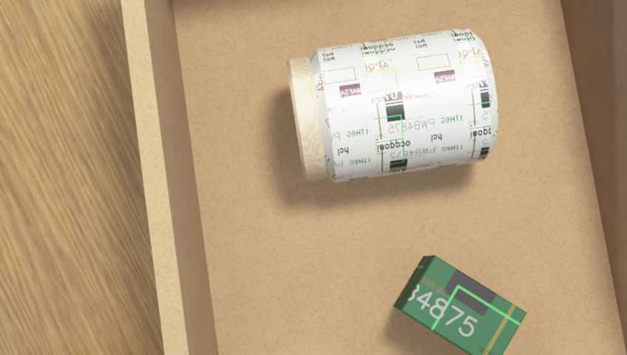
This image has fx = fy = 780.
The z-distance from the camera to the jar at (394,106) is 46.6 cm.
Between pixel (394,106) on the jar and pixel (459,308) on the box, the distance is 13.1 cm.
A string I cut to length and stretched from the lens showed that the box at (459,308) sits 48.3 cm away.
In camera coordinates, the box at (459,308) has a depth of 48.3 cm.
